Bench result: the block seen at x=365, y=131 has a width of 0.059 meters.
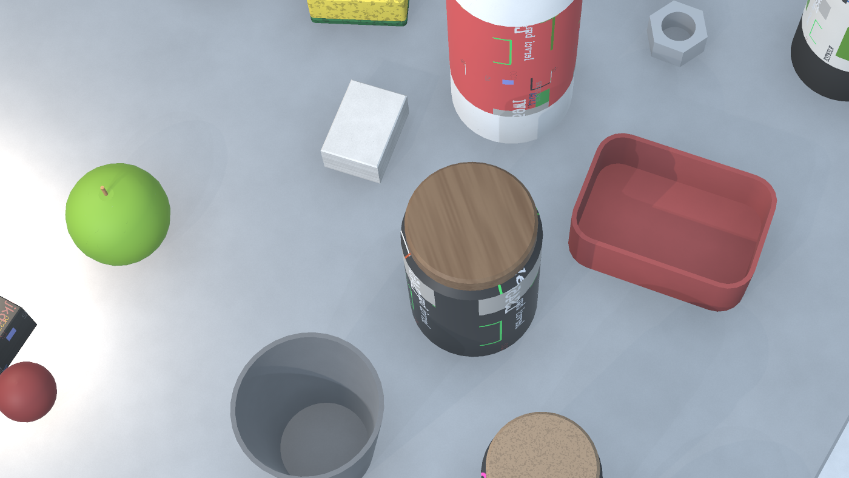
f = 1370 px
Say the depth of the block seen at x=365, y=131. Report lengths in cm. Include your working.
True size ≈ 5.9 cm (from the question)
Edges: (335, 118), (396, 143)
Apparent size = sqrt((396 - 335)^2 + (143 - 118)^2) = 66 px
Depth = focal length * true size / apparent size = 1370 * 5.9 / 66 = 122.5 cm
